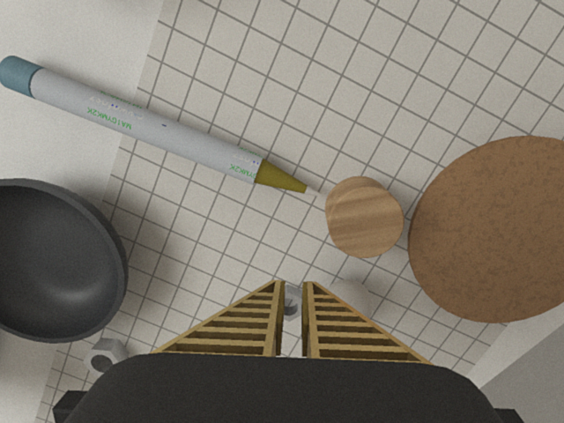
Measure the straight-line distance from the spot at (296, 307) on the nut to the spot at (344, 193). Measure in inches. Around 3 inches, point to point.
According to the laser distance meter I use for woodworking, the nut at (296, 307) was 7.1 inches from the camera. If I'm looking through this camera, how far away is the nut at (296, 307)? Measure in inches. That's 7.1 inches.
